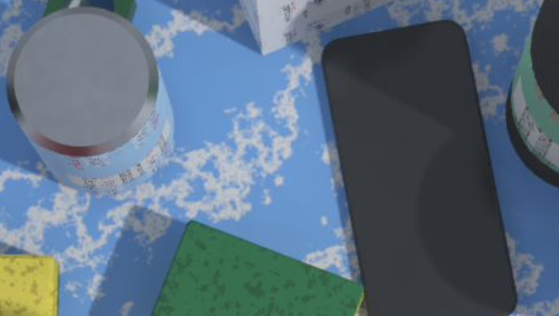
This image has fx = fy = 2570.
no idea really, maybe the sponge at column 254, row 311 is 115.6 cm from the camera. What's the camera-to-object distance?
117.2 cm
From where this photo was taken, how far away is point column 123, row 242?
121.2 cm
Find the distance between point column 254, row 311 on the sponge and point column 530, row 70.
18.4 cm
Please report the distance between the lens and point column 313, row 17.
118.9 cm
